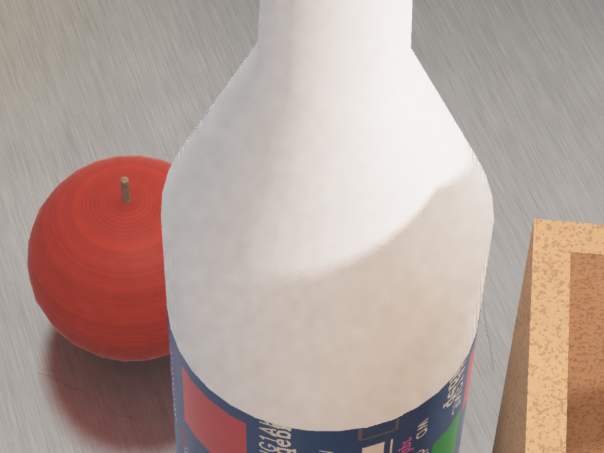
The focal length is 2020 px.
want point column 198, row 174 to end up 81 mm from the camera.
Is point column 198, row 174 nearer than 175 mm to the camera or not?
no

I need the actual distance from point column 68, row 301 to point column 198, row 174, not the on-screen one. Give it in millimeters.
187 mm

